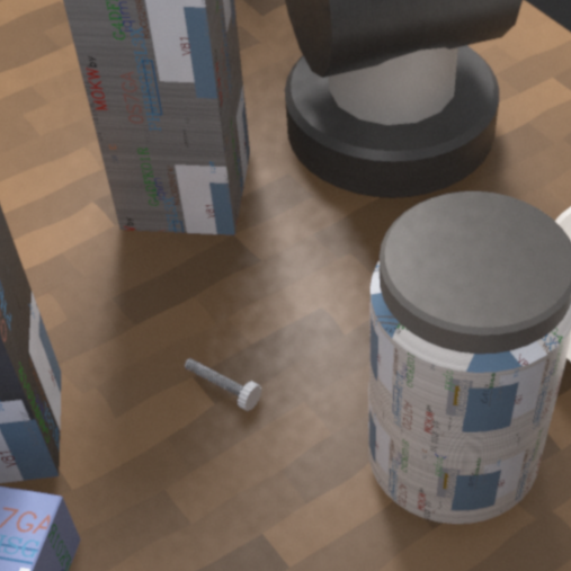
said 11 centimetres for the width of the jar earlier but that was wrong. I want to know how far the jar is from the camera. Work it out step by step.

Actual size: about 7.8 cm
Opposite edges: (370, 354), (564, 360)
Size in the image = sqrt((564 - 370)^2 + (360 - 354)^2) = 194 px
Focal length: about 1070 px
Depth = focal length * actual size / size in the image = 1070 * 7.8 / 194 = 43.0 cm
